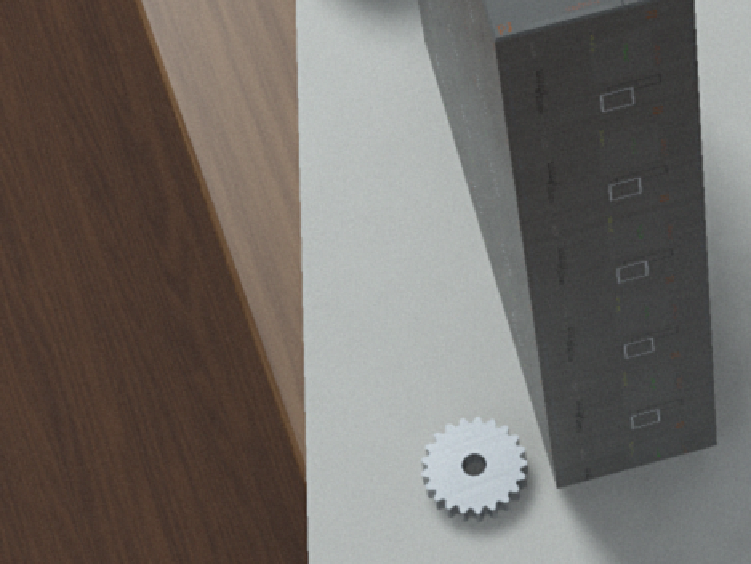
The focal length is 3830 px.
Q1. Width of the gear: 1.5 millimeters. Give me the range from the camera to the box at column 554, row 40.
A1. The depth is 1034 millimeters.

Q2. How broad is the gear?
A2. I think there's been a mix-up: it looks like 35 millimeters, not 1.5 millimeters.

